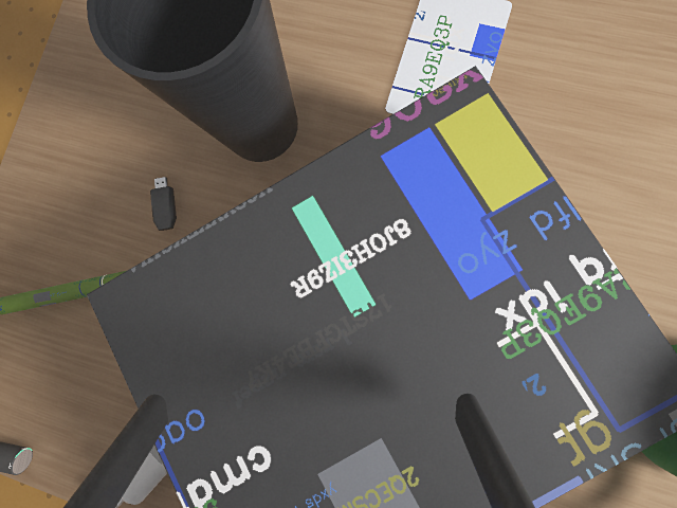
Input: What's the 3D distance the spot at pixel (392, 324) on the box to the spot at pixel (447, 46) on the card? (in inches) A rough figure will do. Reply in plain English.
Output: It's about 7 inches.
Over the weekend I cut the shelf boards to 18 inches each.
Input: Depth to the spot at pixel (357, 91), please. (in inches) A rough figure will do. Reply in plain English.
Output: Estimated at 10 inches.
